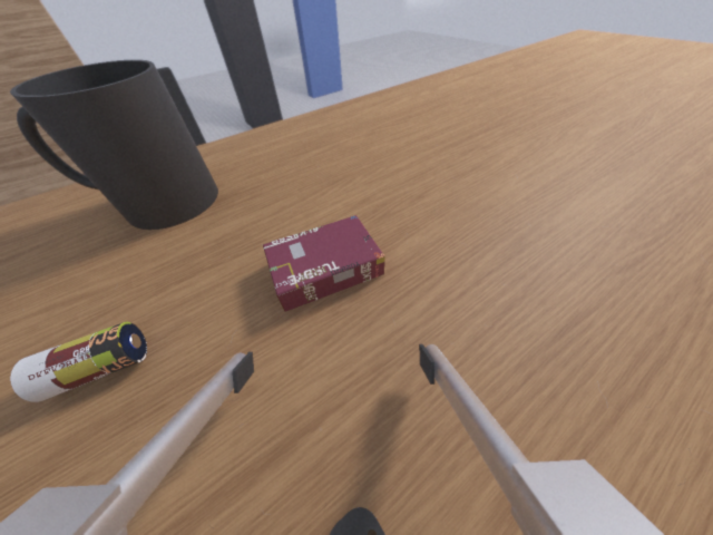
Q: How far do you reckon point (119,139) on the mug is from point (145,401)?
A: 18.2 cm.
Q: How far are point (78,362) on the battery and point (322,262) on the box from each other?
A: 14.4 cm.
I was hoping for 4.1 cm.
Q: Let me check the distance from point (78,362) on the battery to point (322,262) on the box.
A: 14.4 cm.
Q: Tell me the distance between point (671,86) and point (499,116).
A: 29.9 cm.
